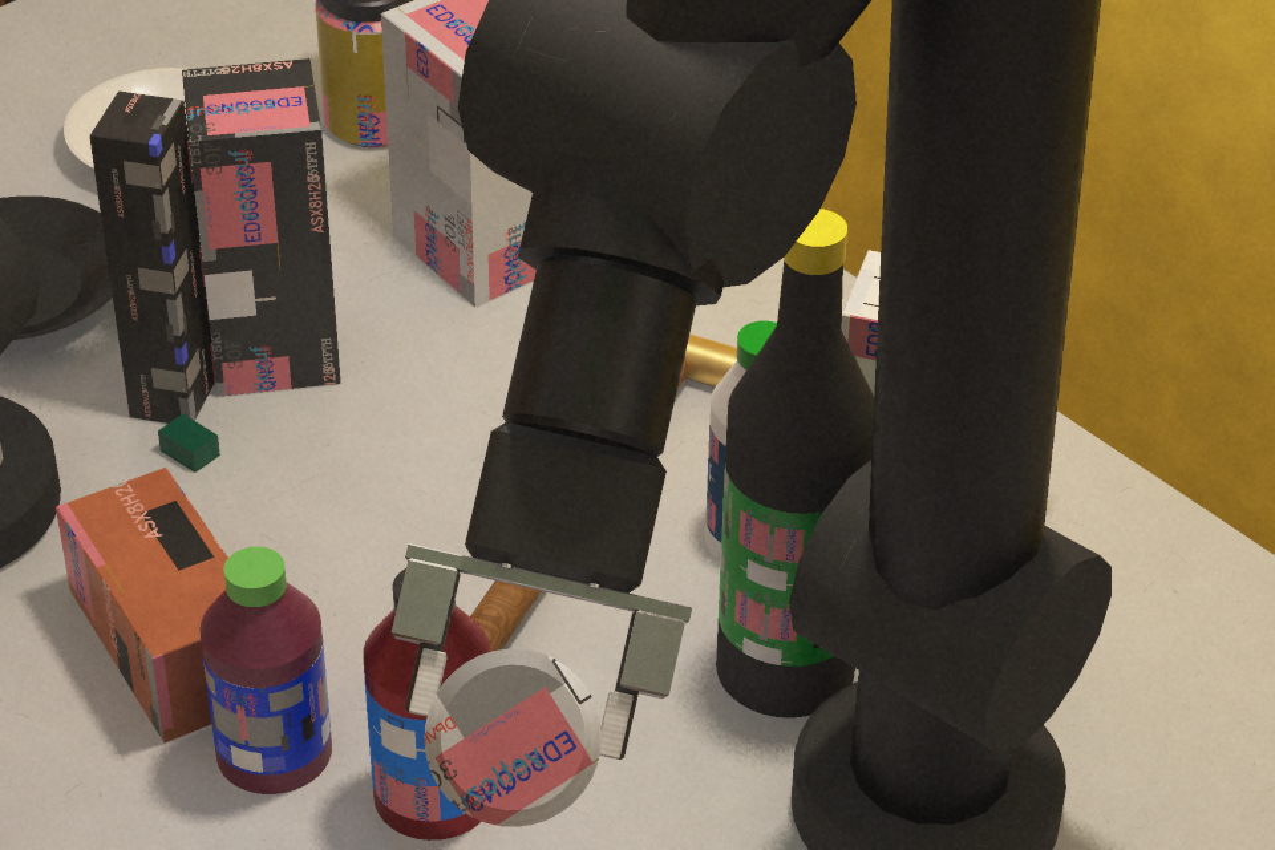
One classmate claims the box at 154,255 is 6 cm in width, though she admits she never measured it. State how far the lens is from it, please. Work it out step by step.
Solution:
Physical size ≈ 5.7 cm
Endpoints: (107, 261), (201, 250)
Apparent size = √((201 − 107)² + (261 − 250)²) = 95 px
Focal length ≈ 2770 px
Depth = focal length × physical size / apparent size = 2770 × 5.7 / 95 = 166.2 cm
